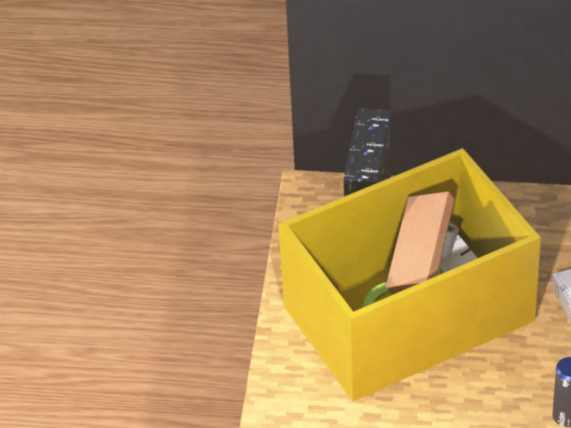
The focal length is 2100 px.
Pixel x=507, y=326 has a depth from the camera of 3.8 metres.
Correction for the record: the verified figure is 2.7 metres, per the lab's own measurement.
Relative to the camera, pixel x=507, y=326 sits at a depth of 2.7 metres.
